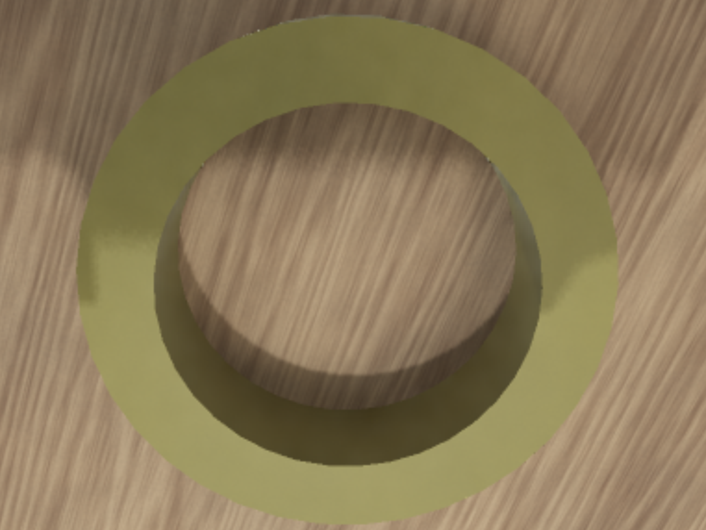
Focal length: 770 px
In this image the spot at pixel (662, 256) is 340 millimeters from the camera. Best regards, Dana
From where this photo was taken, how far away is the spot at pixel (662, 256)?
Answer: 340 millimeters
